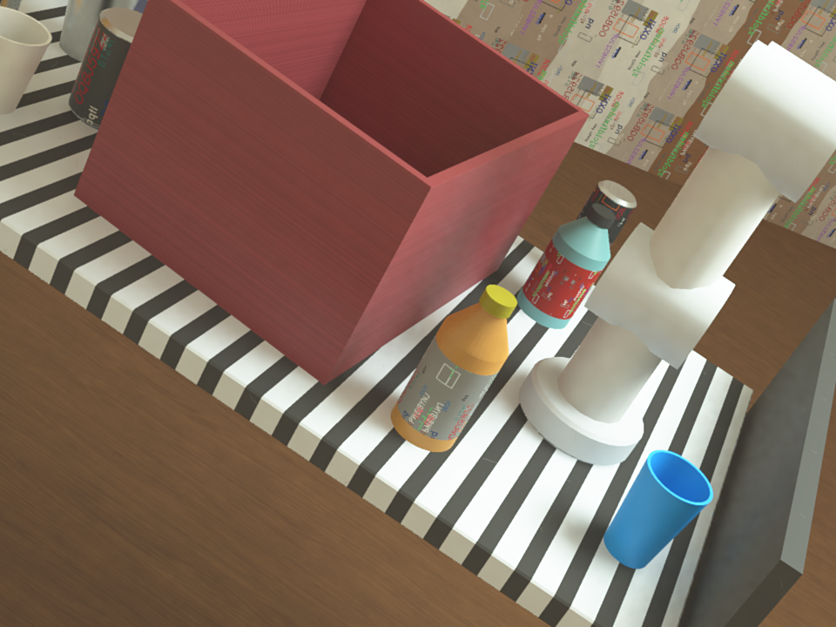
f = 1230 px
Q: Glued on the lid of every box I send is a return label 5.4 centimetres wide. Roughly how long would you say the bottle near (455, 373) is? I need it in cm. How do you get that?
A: Distance ~ 107.0 cm
Edge pixels: (413, 443), (505, 289)
Apparent size = sqrt((505 - 413)**2 + (443 - 289)**2) = 179 px
Actual size = distance * apparent size / focal length = 107.0 * 179 / 1230 = 15.6 cm
